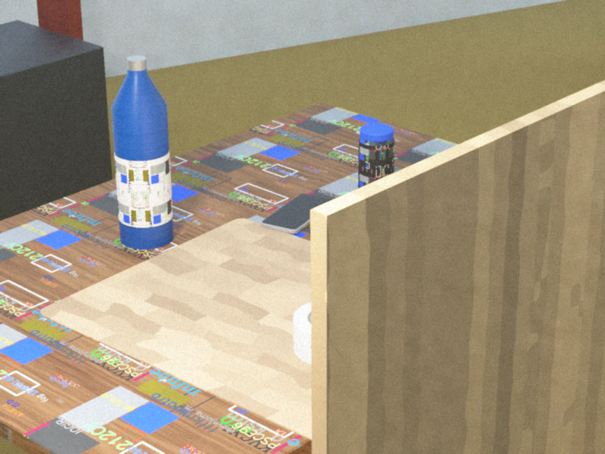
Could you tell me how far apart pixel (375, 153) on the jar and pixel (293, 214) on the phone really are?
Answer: Roughly 0.6ft.
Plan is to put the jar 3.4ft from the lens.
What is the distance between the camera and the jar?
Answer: Roughly 8.1ft.
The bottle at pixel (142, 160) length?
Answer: Roughly 1ft.
